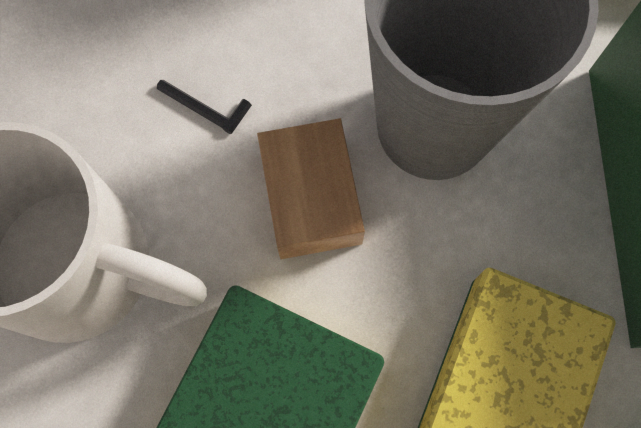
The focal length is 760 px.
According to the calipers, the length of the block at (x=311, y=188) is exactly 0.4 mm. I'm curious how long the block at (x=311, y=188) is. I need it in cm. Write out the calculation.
0.4 mm can't be right, so I'll go by the picture.
Depth ≈ 33.6 cm
Opposite edges: (300, 125), (323, 251)
Apparent size = sqrt((323 - 300)^2 + (251 - 125)^2) = 128 px
Physical size = depth * apparent size / focal length = 33.6 * 128 / 760 = 5.7 cm
